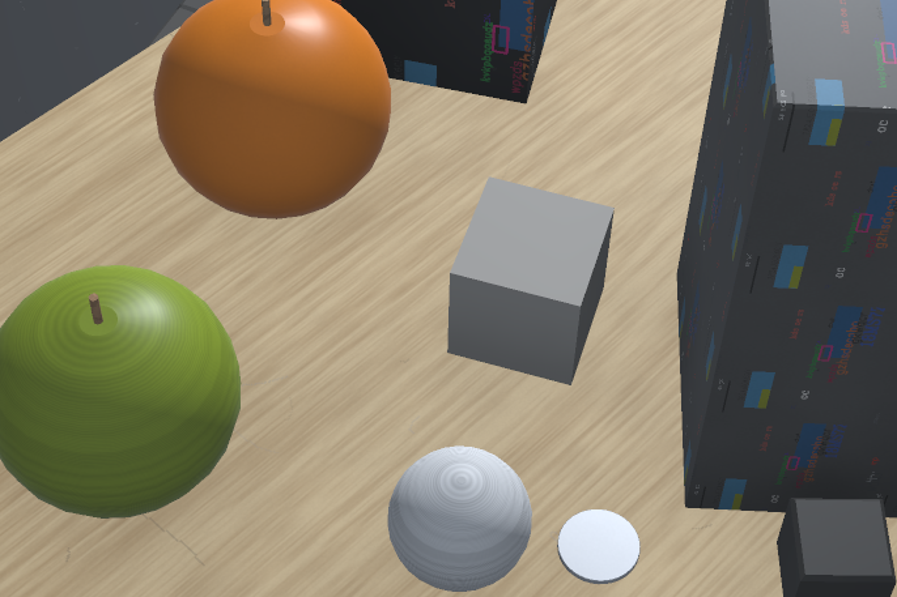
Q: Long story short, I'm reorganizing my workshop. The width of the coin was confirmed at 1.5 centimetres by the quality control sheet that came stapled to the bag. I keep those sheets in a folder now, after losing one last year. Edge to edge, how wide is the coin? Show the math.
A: Actual span = 1.5 cm (given)
So the width is 1.5 cm.
